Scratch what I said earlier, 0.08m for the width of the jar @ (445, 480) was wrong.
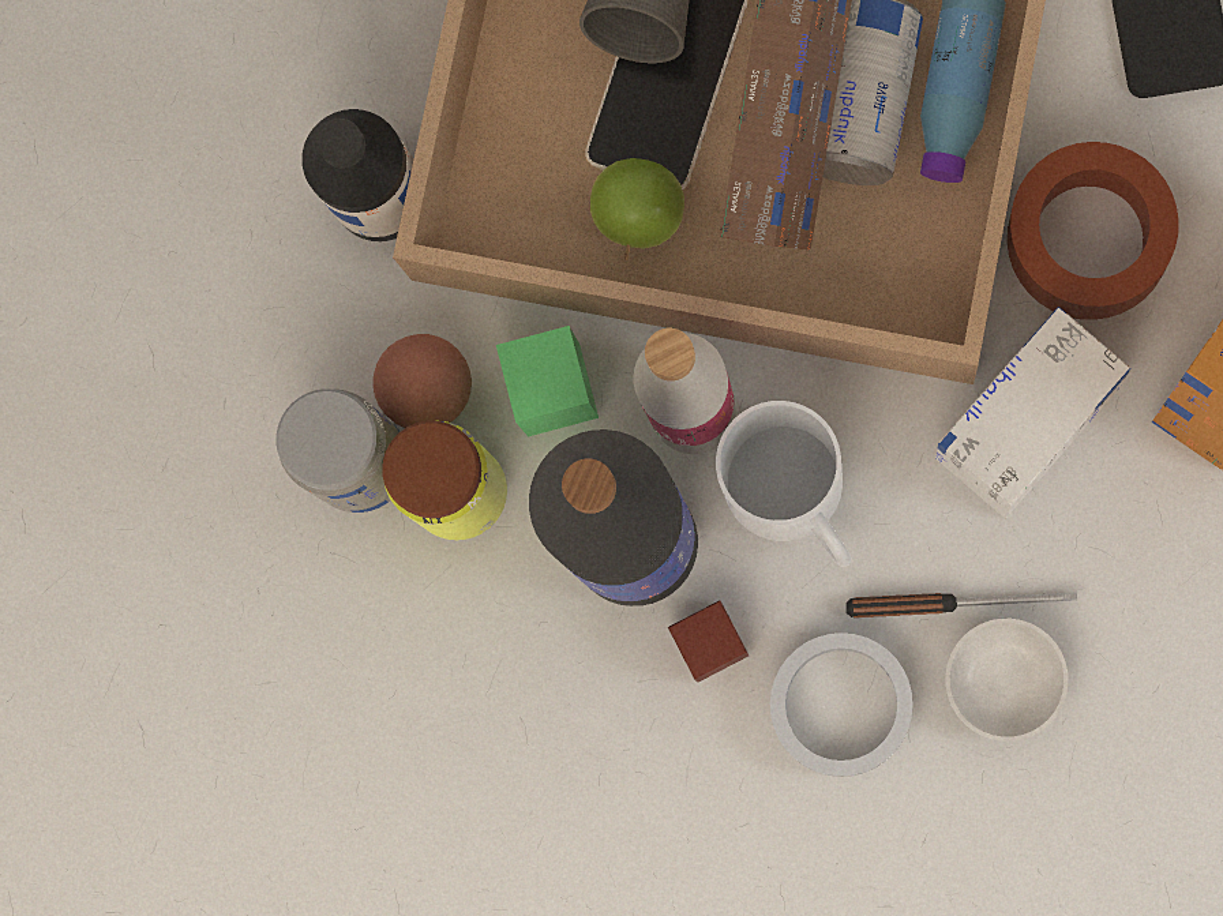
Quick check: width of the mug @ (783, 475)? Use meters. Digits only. 0.08
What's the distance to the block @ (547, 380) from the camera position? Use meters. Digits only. 1.79
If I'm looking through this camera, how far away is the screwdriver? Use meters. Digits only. 1.83
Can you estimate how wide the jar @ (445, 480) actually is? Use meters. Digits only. 0.06
